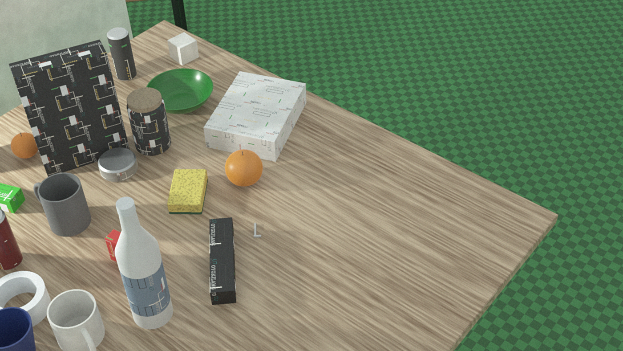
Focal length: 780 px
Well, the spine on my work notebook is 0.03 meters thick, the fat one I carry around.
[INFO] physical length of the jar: 0.16 meters
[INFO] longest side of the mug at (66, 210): 0.13 meters
